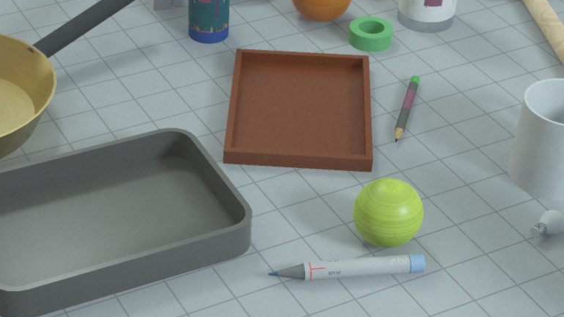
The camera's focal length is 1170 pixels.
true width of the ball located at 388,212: 6 cm
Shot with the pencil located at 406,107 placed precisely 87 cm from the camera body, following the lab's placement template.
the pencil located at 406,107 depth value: 87 cm
